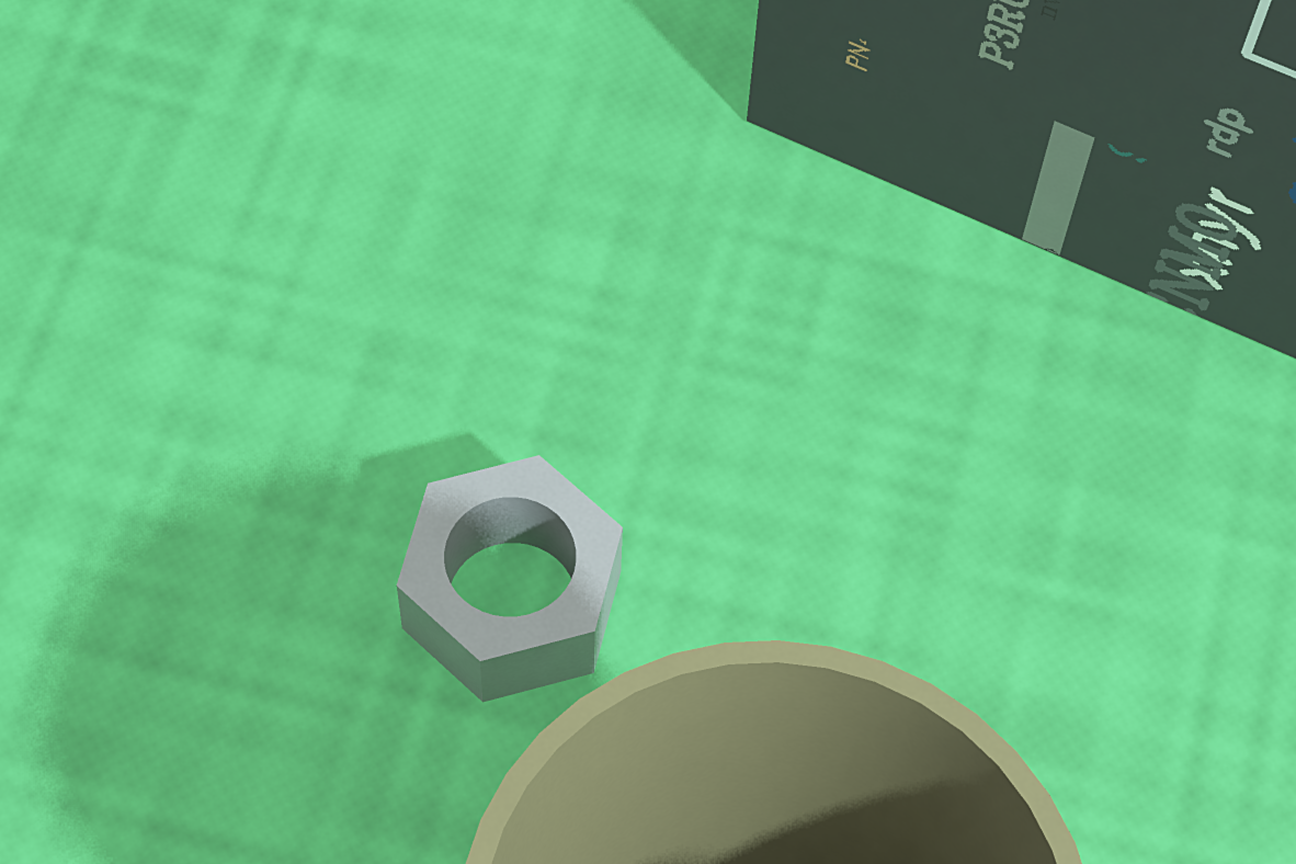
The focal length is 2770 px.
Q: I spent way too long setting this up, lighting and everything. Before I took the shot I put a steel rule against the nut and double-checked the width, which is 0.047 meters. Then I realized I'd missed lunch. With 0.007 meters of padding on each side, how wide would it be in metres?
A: 0.061 meters
